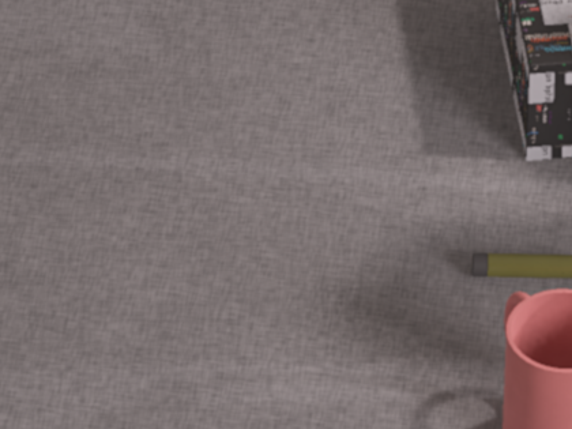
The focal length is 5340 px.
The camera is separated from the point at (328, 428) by 3.85 metres.
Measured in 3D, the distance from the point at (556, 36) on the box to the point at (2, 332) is 0.47 metres.
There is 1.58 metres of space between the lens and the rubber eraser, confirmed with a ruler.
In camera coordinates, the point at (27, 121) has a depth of 4.08 metres.
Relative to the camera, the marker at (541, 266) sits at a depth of 3.95 metres.
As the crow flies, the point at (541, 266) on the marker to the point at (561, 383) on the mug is 0.22 metres.
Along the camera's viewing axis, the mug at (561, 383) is 3.74 metres out.
